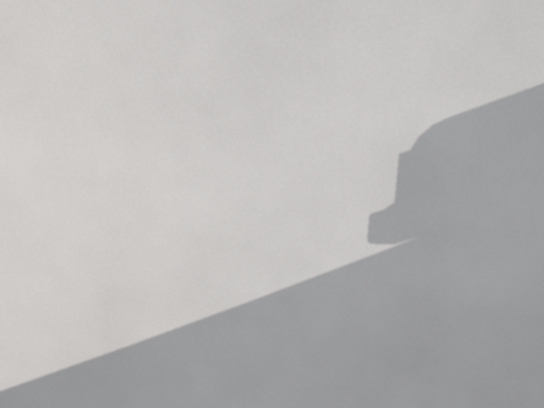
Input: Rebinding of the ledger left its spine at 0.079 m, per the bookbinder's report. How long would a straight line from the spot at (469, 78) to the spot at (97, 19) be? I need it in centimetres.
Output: Roughly 11 cm.
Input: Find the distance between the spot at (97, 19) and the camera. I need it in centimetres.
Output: It's roughly 19.1 cm from the lens.
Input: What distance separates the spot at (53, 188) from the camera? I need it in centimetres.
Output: Looks like 20.4 cm.
